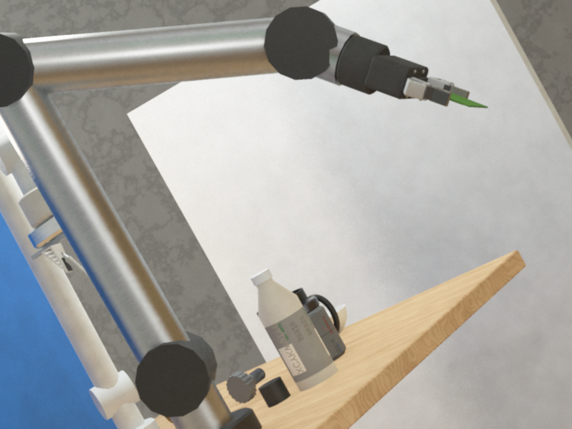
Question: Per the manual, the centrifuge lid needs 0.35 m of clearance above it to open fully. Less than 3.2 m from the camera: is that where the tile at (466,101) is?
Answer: Yes.

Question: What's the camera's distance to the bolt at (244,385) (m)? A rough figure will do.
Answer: 2.9

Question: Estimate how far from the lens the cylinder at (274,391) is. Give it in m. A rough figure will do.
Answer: 2.7

